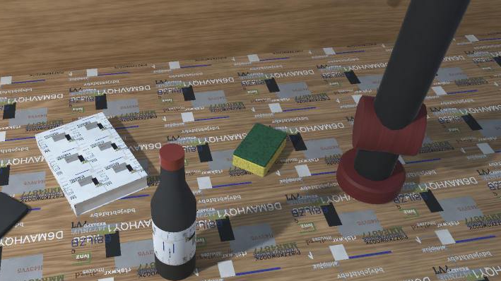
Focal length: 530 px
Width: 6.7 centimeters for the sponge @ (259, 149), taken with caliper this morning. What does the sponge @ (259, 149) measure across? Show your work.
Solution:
Real size ~ 6.7 cm (your figure)
No estimate is needed, so the answer is 6.7 cm.
